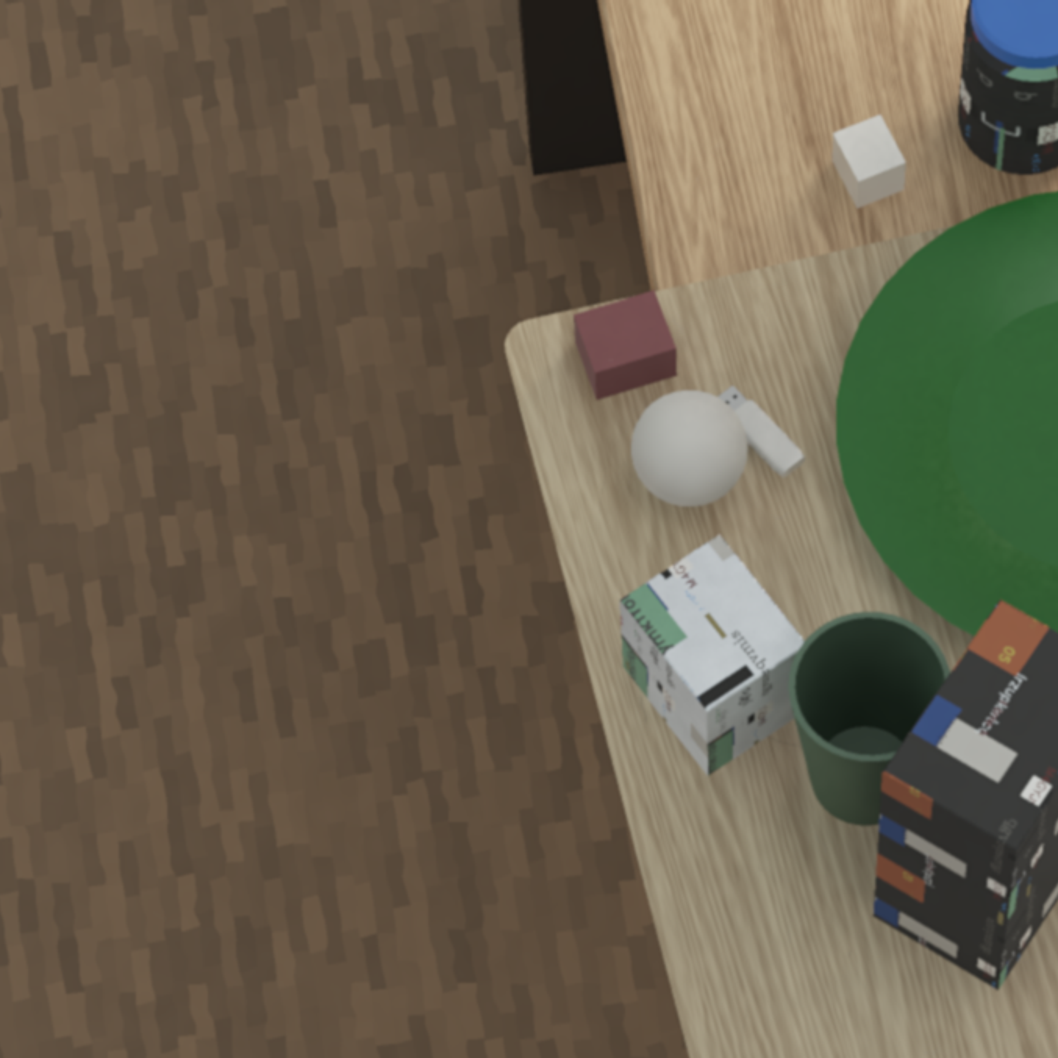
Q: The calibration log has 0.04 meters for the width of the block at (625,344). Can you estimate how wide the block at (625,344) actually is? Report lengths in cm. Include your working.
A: True size = 4.0 cm (from the question)
So the width is 4.0 cm.
